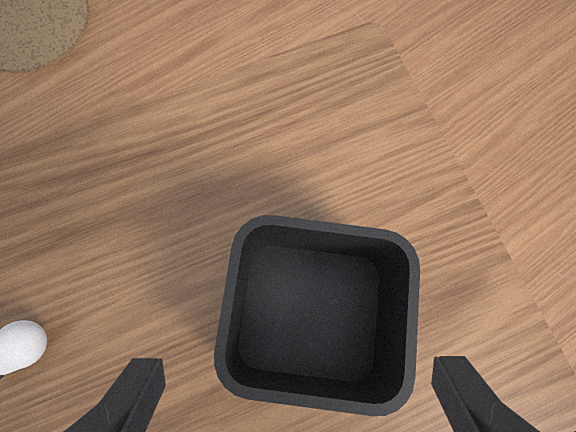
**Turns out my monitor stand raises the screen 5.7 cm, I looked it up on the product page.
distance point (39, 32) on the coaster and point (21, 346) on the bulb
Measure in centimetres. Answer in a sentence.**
As the crow flies, point (39, 32) on the coaster to point (21, 346) on the bulb is 23.7 cm.

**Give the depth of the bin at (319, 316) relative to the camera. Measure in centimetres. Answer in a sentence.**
The distance from the camera to the bin at (319, 316) is 26 cm.

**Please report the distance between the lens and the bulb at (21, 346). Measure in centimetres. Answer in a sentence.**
The bulb at (21, 346) has a depth from the camera of 23.1 cm.

